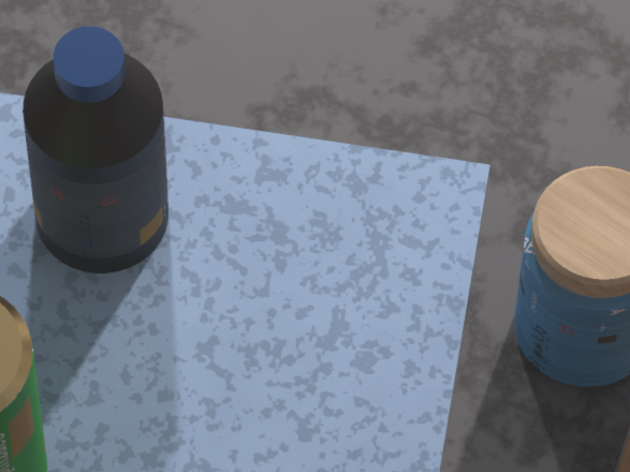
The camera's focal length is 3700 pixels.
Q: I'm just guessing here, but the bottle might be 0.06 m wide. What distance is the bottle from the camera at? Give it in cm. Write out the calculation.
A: True span ≈ 5.9 cm
Edges: (28, 154), (164, 145)
Span in the image = √((164 − 28)² + (154 − 145)²) = 136 px
Depth = focal length × true span ÷ span in the image = 3700 × 5.9 ÷ 136 = 160.5 cm
